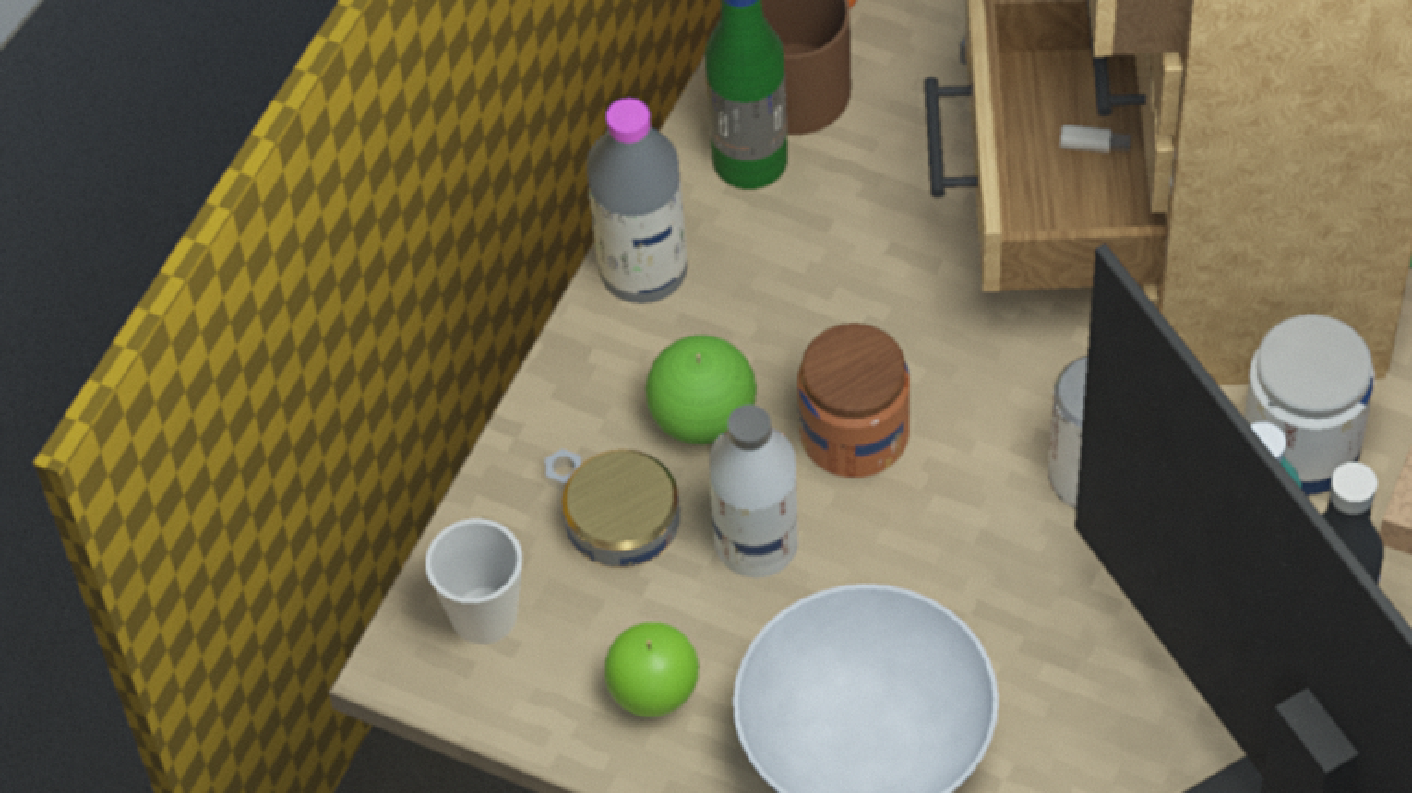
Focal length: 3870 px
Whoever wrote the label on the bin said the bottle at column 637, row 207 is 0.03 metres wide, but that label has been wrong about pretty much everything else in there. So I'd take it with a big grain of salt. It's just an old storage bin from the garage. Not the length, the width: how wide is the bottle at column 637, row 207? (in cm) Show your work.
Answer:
Distance ~ 286.4 cm
Opposite edges: (590, 206), (680, 197)
Apparent span = sqrt((680 - 590)**2 + (206 - 197)**2) = 90 px
Actual span = distance * apparent span / focal length = 286.4 * 90 / 3870 = 6.7 cm
